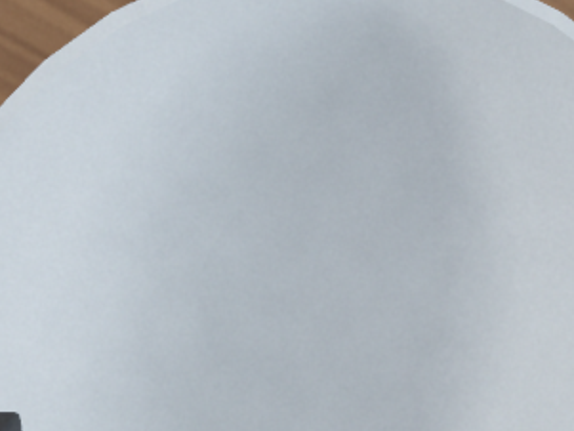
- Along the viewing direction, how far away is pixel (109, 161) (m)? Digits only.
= 0.218
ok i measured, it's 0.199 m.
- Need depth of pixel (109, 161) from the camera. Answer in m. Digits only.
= 0.199
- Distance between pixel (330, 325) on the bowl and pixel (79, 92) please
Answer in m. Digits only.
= 0.09
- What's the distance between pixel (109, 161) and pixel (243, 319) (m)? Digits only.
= 0.055
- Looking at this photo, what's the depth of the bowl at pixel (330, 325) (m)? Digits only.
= 0.229
